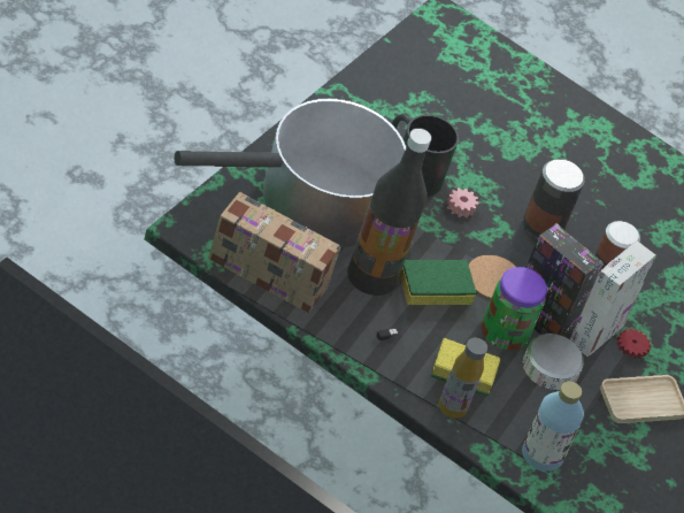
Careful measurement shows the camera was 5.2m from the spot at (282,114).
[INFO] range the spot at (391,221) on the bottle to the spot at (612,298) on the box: 0.3m
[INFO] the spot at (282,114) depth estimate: 5.2m
